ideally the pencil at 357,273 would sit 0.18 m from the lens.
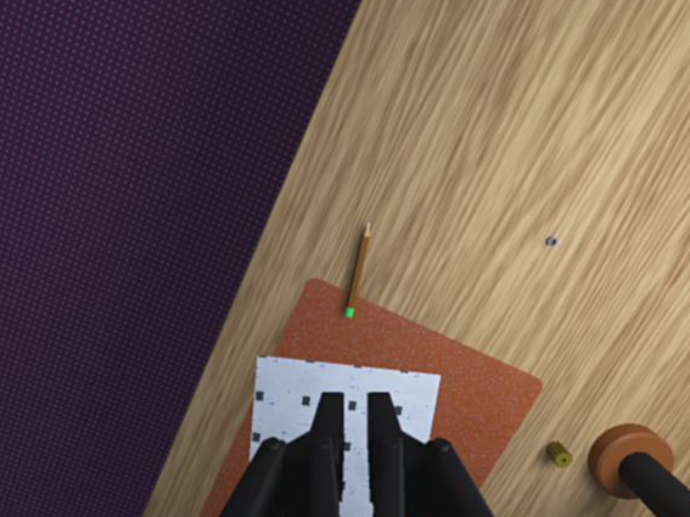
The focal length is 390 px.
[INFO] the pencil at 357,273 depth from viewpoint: 0.411 m
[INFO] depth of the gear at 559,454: 0.433 m
